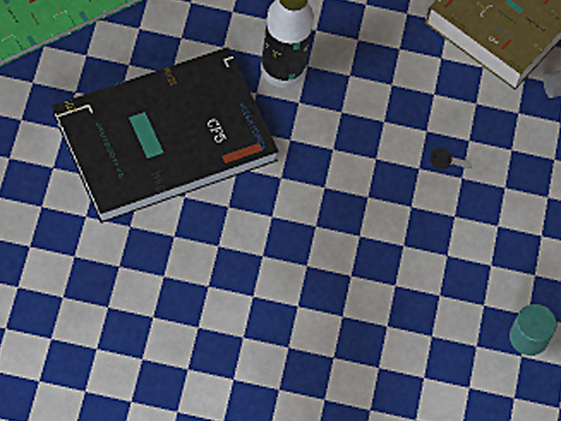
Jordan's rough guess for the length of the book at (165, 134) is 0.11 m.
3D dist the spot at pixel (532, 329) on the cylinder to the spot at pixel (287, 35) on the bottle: 0.39 m.
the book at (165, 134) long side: 0.2 m.
